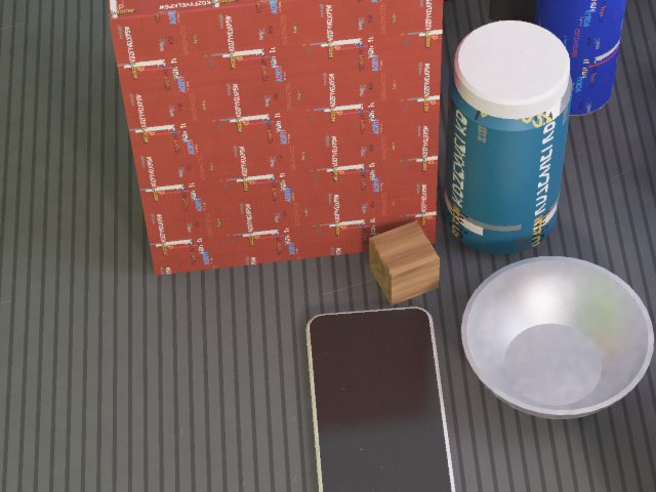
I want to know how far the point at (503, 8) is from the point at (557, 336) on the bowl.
Around 24.8 centimeters.
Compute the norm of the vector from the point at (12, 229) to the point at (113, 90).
Roughly 12.3 centimeters in a straight line.
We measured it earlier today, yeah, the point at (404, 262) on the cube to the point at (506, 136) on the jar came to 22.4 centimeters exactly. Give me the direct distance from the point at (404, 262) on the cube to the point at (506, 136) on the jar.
The answer is 22.4 centimeters.
